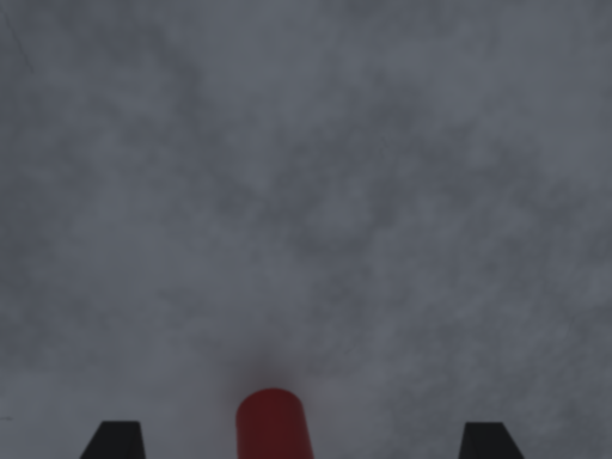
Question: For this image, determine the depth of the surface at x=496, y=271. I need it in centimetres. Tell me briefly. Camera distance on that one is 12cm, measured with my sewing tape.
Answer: Depth: 12cm.

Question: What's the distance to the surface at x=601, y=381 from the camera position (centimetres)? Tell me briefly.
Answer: Depth: 13.9cm.

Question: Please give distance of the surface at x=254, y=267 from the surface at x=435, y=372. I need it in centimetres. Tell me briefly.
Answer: 5.6cm

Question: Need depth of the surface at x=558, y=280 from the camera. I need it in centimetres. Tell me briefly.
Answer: 12.4cm from the camera.

